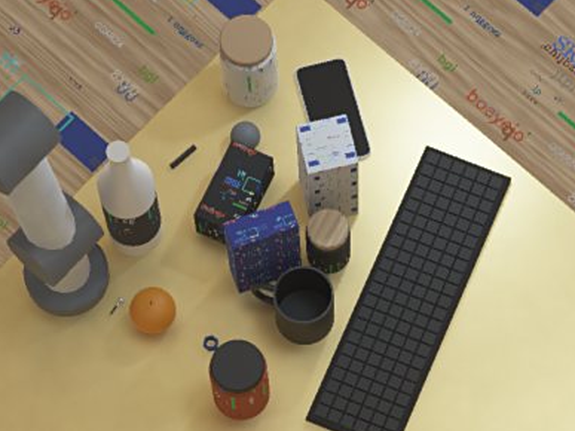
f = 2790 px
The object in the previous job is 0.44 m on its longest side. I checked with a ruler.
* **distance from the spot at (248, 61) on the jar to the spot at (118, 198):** 0.28 m
